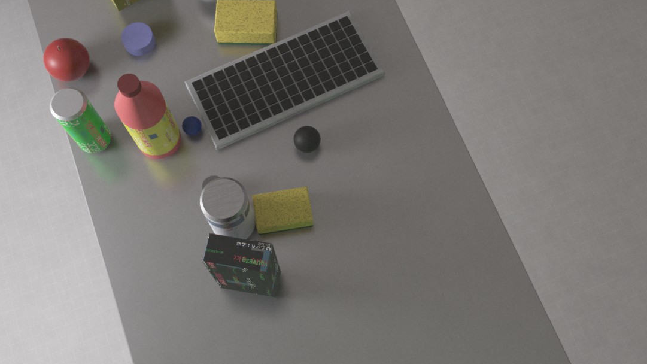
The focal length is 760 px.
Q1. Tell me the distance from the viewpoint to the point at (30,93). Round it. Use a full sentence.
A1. The point at (30,93) is at a depth of 217 cm.

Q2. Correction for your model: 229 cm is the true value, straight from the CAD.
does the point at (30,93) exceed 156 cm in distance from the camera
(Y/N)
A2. Y

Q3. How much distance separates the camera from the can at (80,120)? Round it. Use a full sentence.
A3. In camera coordinates, the can at (80,120) has a depth of 117 cm.

